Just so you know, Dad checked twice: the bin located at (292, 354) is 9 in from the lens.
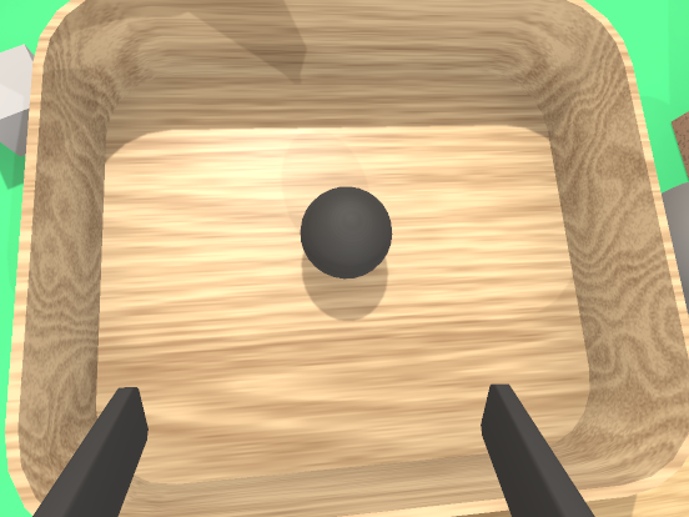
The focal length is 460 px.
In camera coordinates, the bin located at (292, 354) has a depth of 9 in.
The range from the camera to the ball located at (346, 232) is 8 in.
